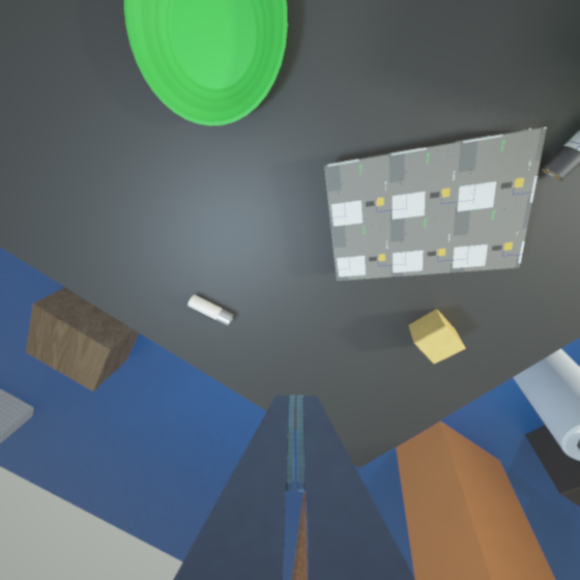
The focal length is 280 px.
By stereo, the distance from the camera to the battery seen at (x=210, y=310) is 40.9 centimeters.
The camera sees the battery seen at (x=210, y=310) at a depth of 40.9 centimeters.
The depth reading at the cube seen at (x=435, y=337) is 33.2 centimeters.
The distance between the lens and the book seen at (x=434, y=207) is 28.4 centimeters.
